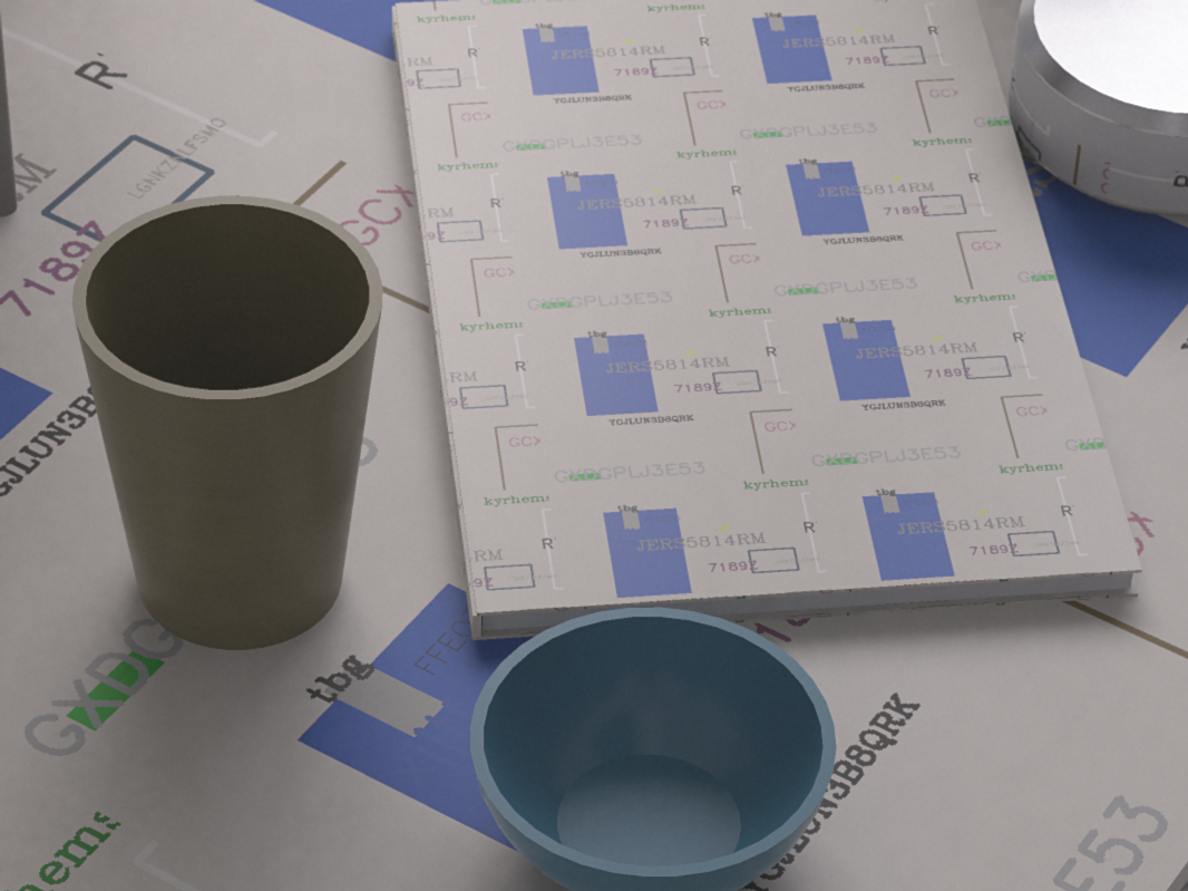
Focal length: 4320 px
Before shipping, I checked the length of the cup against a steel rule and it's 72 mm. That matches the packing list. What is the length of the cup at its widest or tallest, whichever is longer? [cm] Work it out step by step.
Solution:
True size = 7.2 cm, as given
There's nothing to calculate: the length is 7.2 cm.
